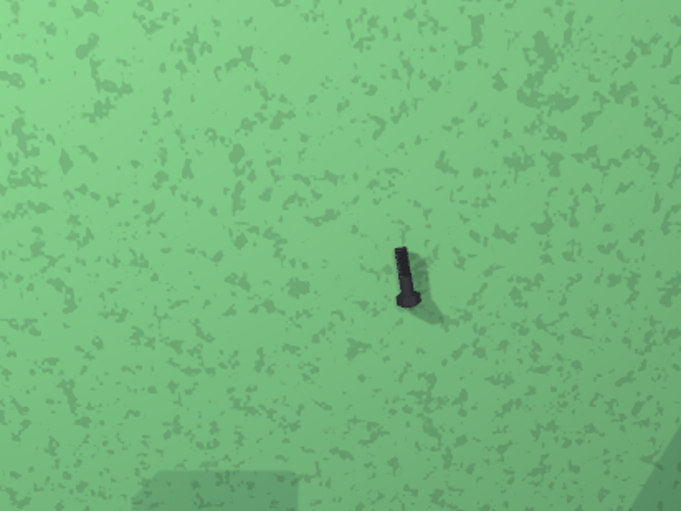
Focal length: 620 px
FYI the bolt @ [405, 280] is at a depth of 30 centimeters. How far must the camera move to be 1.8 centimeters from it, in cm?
28.2 centimeters
